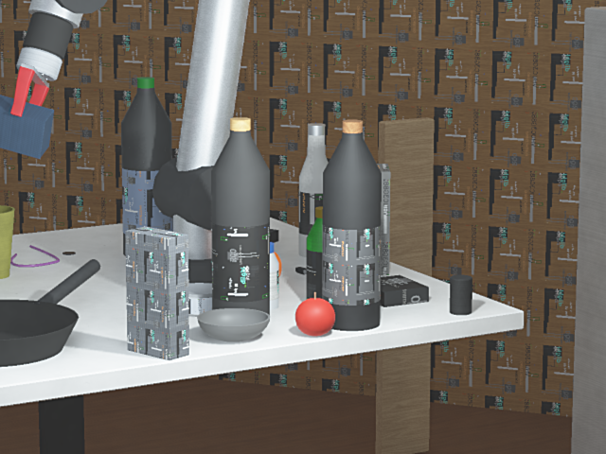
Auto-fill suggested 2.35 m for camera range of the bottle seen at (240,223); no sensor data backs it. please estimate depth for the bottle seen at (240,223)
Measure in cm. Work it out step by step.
Actual size ≈ 28.5 cm
Edge pixels: (240, 117), (240, 307)
Apparent size = 307 − 117 = 190 px
Focal length ≈ 1960 px
Distance from the camera = focal length × actual size / apparent size = 1960 × 28.5 / 190 = 294.0 cm
